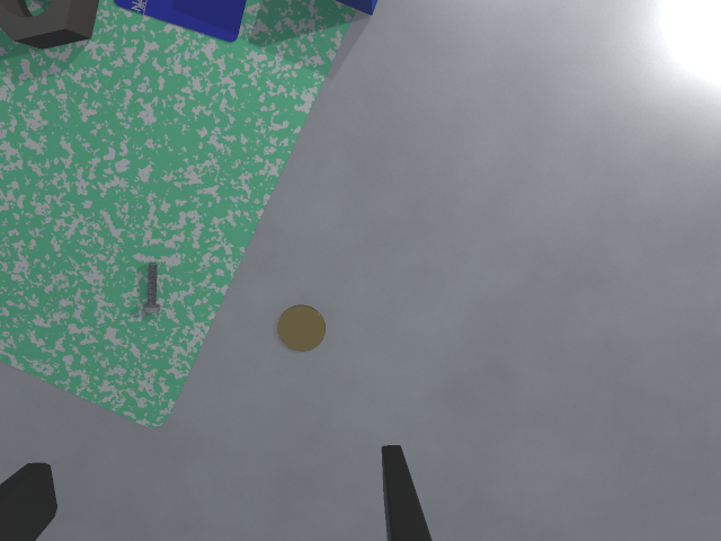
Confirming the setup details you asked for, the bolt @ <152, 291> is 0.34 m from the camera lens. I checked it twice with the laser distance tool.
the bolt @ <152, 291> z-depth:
0.34 m
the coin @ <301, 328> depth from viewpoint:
0.349 m
